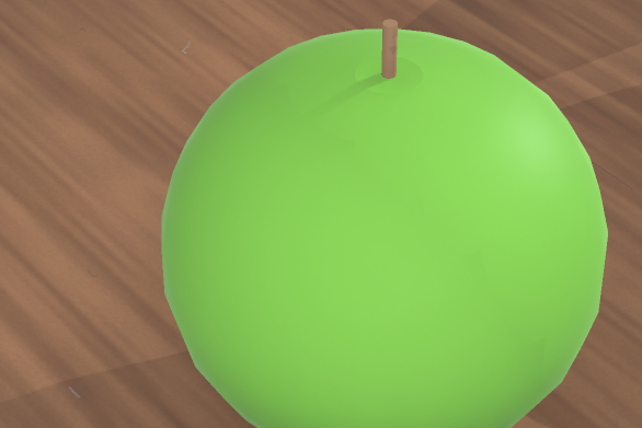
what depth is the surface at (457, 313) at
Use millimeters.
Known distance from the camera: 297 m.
It looks closer to 297 millimeters, so I'd double-check that 297 m.
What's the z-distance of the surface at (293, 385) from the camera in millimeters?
306 millimeters
